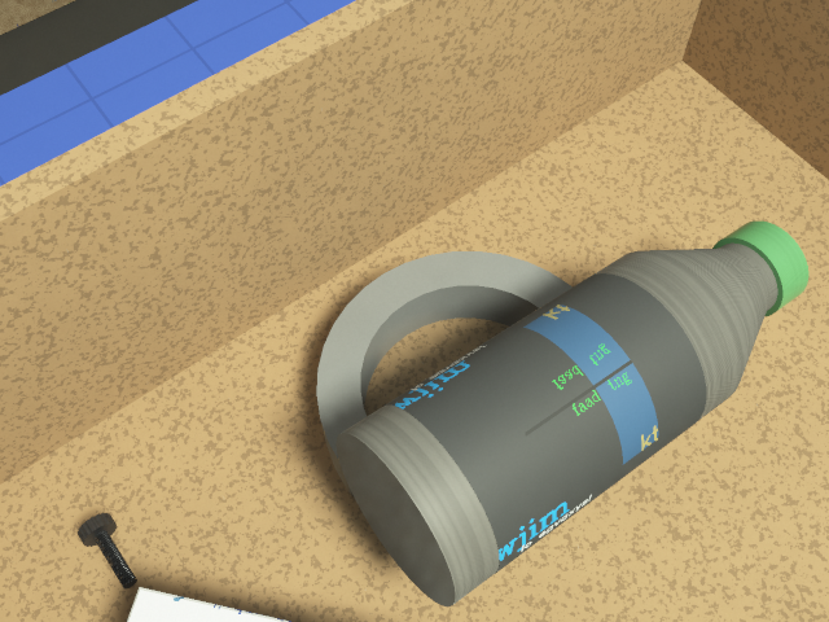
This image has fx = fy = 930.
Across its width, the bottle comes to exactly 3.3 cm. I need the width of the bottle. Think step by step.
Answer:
Real size = 3.3 cm (as stated)
No estimate is needed, so the answer is 3.3 cm.
